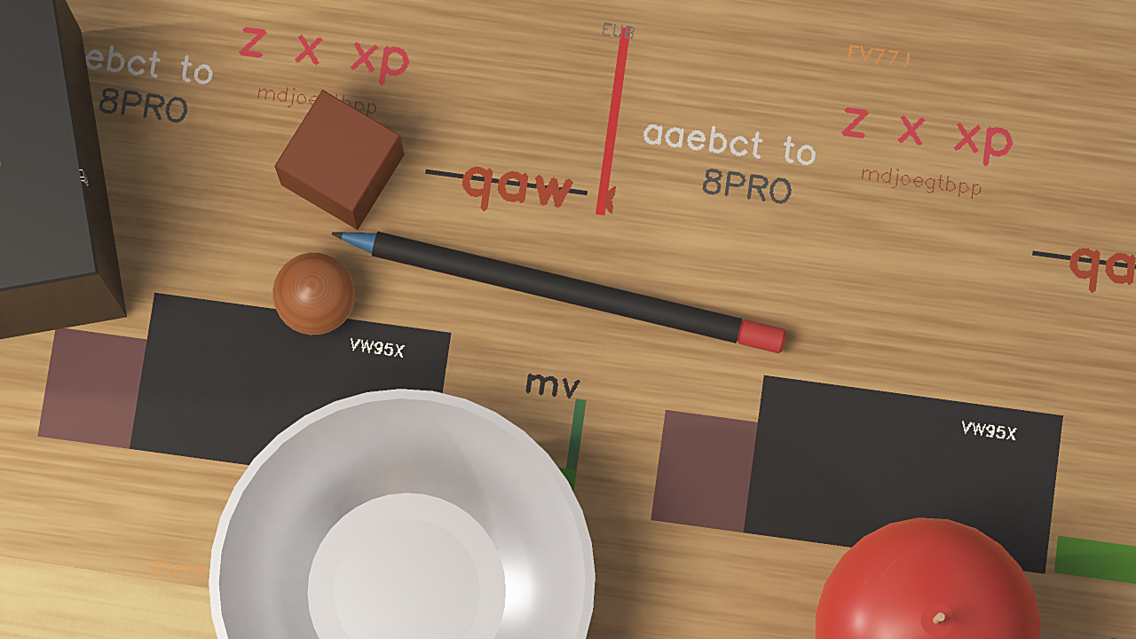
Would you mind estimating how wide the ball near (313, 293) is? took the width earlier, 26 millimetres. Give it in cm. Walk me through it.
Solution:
Real size = 2.6 cm (given)
So the width is 2.6 cm.
